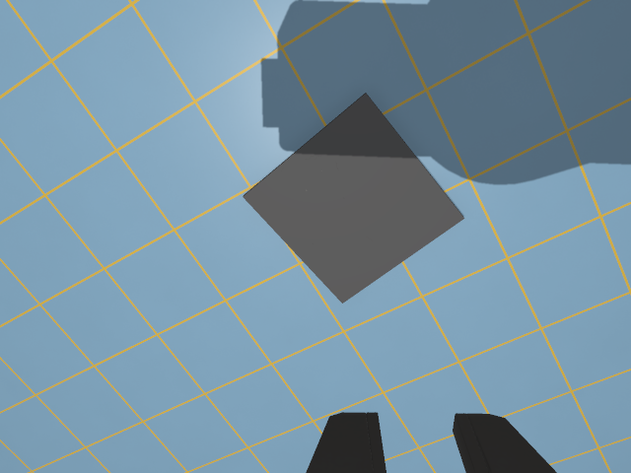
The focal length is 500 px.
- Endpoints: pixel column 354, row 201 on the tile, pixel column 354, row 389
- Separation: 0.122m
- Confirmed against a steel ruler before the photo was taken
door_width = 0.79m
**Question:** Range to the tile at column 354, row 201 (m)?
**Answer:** around 0.255m

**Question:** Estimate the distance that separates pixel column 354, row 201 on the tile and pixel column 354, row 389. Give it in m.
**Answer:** 0.122m

